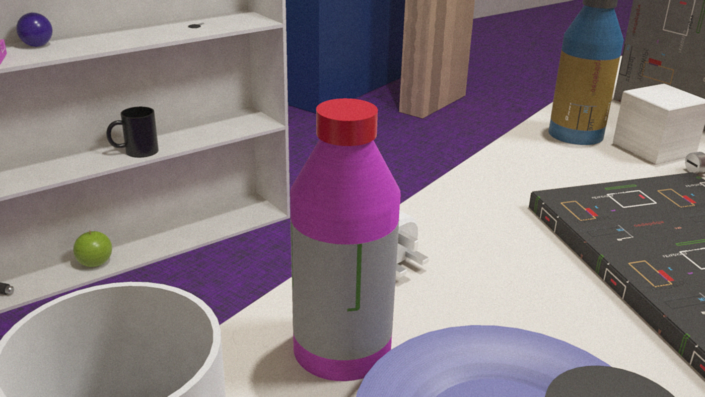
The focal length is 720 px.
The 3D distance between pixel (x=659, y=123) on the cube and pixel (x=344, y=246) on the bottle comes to 409 mm.
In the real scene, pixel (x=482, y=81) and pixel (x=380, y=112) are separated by 564 mm, point to point.
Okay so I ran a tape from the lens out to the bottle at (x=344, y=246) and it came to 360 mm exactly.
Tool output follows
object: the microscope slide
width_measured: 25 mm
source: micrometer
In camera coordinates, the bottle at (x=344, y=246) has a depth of 360 mm.
